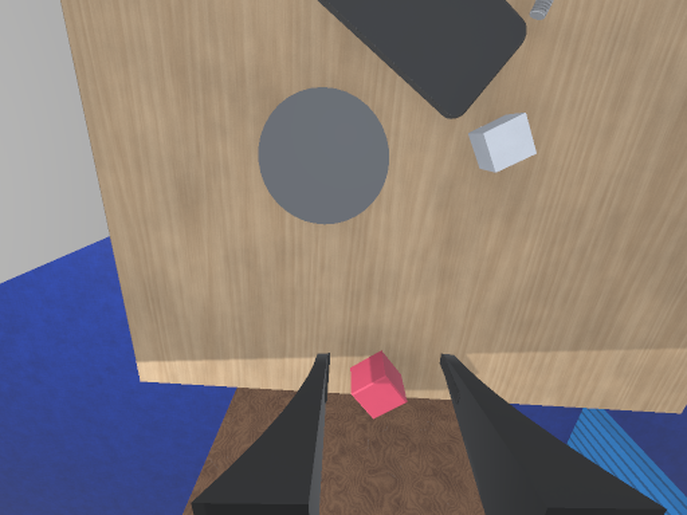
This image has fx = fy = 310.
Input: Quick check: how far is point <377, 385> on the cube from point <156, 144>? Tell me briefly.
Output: Somewhere around 258 millimetres.
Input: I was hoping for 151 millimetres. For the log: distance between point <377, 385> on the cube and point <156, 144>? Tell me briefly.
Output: About 258 millimetres.
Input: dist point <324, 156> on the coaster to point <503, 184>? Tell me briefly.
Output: My estimate is 139 millimetres.
